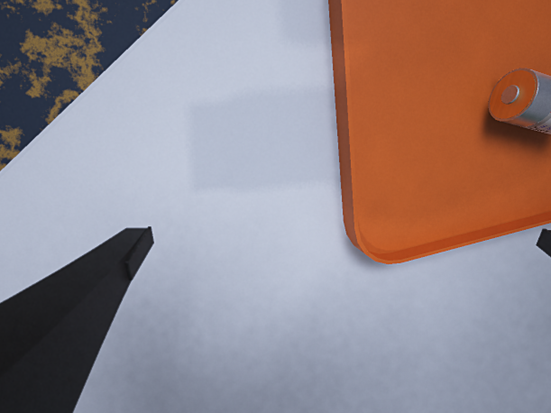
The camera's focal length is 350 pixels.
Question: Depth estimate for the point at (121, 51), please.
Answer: 0.932 m

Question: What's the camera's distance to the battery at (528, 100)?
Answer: 0.167 m

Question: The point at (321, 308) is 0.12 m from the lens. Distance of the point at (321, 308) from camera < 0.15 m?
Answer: yes

